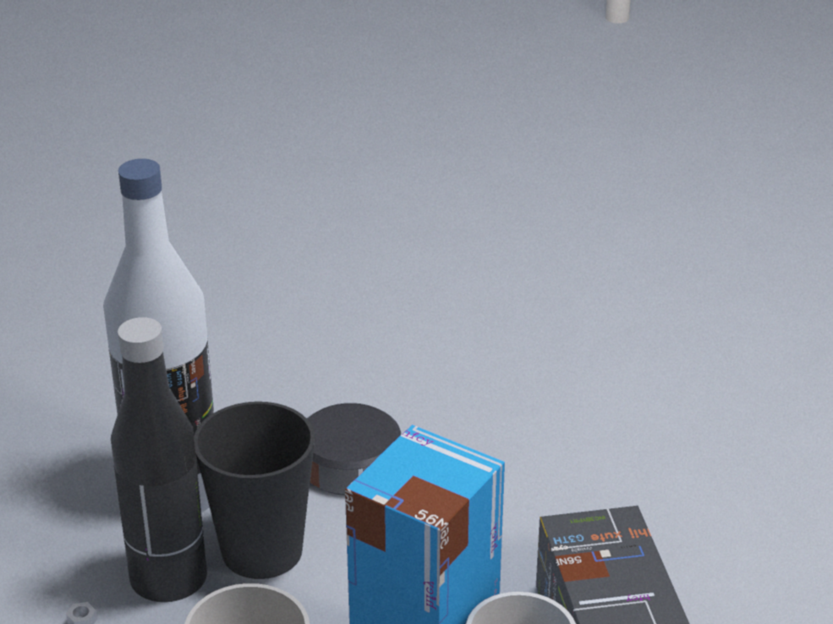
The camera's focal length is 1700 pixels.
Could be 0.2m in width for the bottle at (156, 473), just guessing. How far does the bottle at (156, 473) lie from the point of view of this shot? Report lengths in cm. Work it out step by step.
Real size ≈ 5.9 cm
Opposite edges: (114, 463), (195, 455)
Size in the image = √((195 - 114)² + (463 - 455)²) = 81 px
Distance = focal length · real size / size in the image = 1700 · 5.9 / 81 = 123.8 cm
